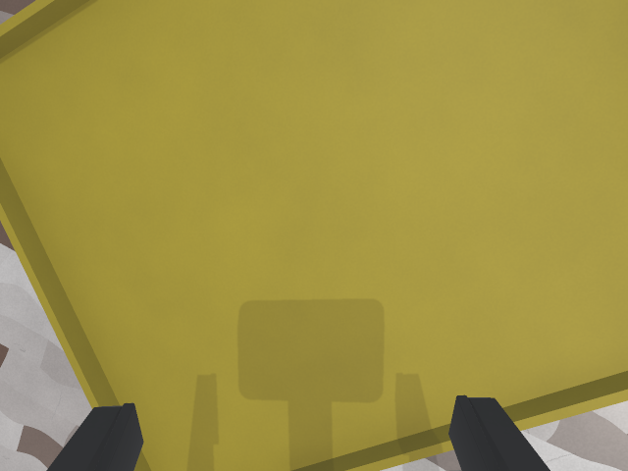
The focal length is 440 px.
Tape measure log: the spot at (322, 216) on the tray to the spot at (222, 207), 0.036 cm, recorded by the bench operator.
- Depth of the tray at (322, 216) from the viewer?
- 0.151 m
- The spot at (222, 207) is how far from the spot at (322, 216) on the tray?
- Roughly 0.036 m. The 0.036 cm figure must have the wrong number or unit.
